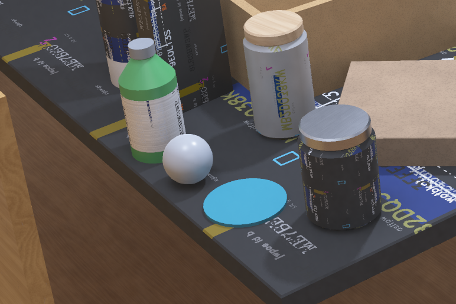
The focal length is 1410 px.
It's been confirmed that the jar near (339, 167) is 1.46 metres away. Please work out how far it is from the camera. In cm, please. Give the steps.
Distance = 146.0 cm (as stated)
So the depth is 146.0 cm.
